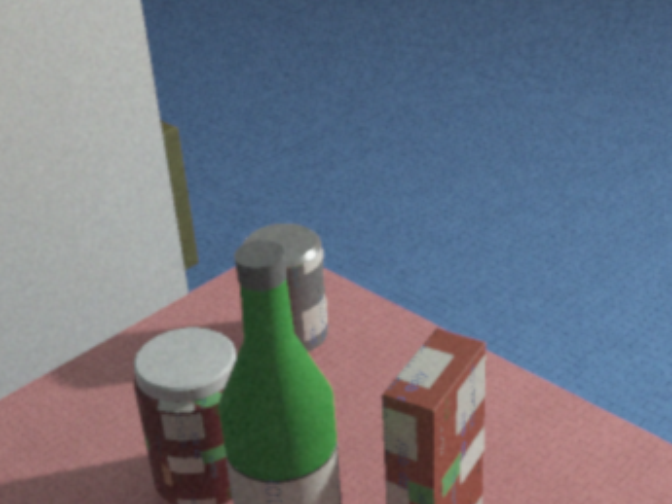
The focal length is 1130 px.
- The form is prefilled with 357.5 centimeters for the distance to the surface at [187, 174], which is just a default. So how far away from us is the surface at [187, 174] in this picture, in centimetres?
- 299.5 centimeters or so.
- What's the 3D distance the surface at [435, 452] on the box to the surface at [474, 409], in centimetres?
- Around 6.5 centimeters, point to point.
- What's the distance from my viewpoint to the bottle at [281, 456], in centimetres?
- Somewhere near 71.7 centimeters.
